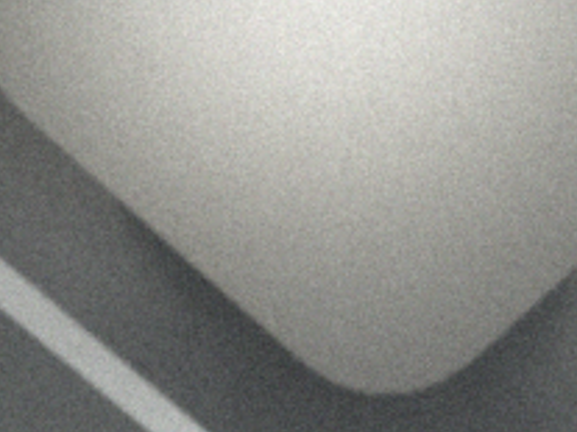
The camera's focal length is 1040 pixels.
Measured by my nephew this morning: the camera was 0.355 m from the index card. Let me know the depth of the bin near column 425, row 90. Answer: 0.178 m
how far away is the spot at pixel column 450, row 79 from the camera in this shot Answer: 0.177 m
